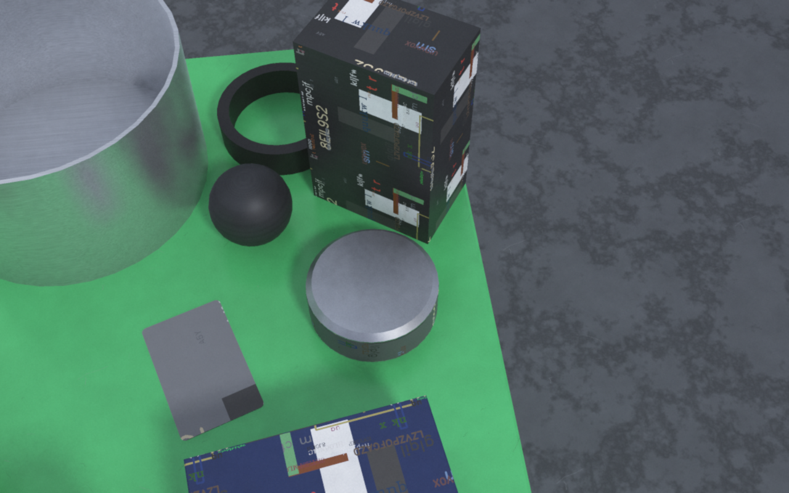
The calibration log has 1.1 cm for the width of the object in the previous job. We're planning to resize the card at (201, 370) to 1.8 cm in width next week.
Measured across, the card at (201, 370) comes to 5.3 cm.
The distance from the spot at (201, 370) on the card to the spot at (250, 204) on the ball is 11 cm.
